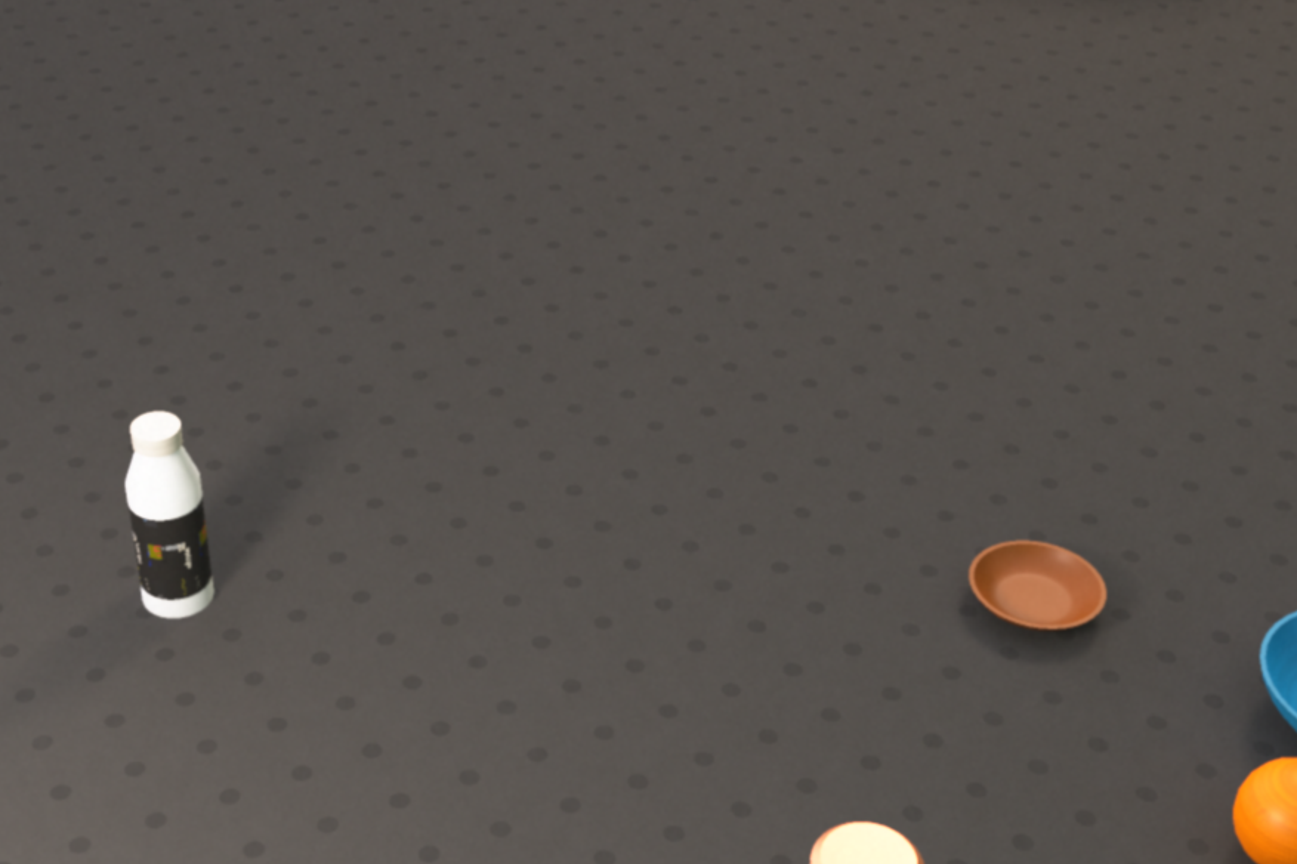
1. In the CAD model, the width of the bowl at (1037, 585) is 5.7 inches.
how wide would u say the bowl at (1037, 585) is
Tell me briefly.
5.7 inches
